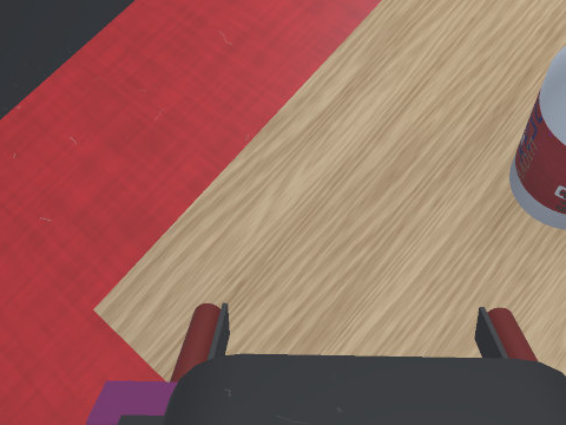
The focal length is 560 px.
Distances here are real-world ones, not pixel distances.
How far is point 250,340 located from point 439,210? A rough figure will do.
Measured in 3D, the distance from point 250,340 to point 439,210 is 4 inches.

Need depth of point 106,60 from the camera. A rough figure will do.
Seen from the camera, point 106,60 lies at a depth of 13 inches.

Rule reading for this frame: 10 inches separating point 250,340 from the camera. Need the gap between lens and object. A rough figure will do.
The distance between the lens and point 250,340 is 10 inches.

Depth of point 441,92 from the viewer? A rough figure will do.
Seen from the camera, point 441,92 lies at a depth of 11 inches.

